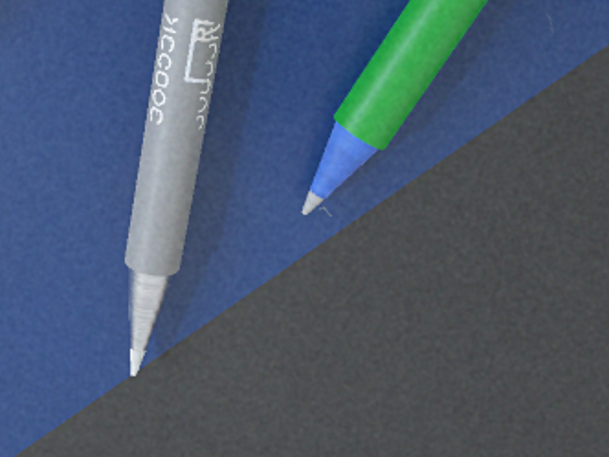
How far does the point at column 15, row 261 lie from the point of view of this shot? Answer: Approx. 0.238 m.
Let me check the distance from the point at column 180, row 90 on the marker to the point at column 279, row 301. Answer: Approx. 0.067 m.
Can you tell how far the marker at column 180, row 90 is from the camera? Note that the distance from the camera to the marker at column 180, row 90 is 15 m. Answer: That 15 m doesn't fit this picture. I'd estimate 0.211 m.
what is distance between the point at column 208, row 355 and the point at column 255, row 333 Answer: Approx. 0.015 m.
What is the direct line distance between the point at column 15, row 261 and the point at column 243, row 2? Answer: Approx. 0.088 m.
